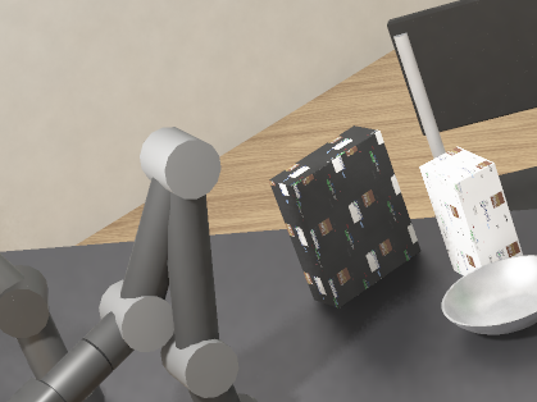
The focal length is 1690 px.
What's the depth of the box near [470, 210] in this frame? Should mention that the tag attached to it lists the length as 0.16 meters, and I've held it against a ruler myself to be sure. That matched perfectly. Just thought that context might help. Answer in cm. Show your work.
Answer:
Real size = 16.0 cm (given)
Edges: (451, 150), (489, 262)
Size in the image = sqrt((489 - 451)**2 + (262 - 150)**2) = 118 px
Depth = focal length * real size / size in the image = 1690 * 16.0 / 118 = 229.2 cm
